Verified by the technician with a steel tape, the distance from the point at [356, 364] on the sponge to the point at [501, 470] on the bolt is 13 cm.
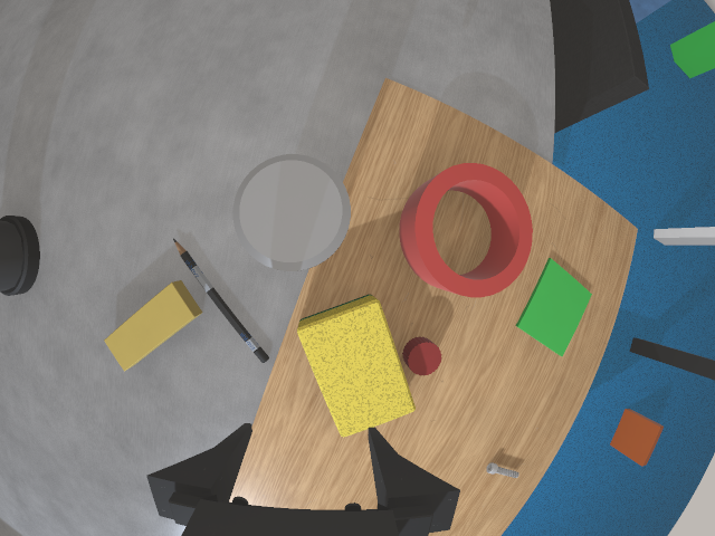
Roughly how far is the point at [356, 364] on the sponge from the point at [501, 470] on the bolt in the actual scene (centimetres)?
13 cm.

